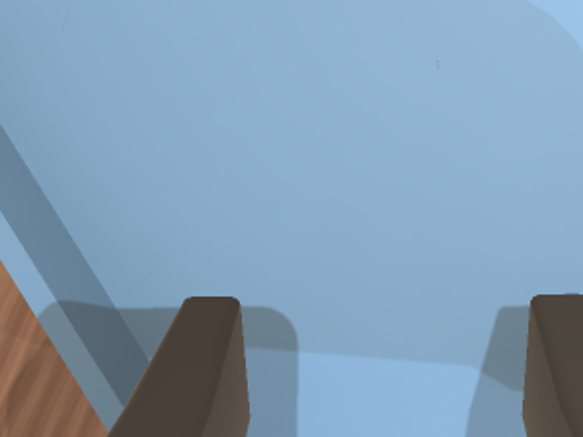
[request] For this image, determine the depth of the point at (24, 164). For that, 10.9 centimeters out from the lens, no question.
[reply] 10.9 centimeters
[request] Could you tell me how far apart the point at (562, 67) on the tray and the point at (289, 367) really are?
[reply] ~5.1 centimeters
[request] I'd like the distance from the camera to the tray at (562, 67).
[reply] ~9.2 centimeters
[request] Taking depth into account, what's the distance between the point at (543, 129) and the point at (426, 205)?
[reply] ~1.7 centimeters
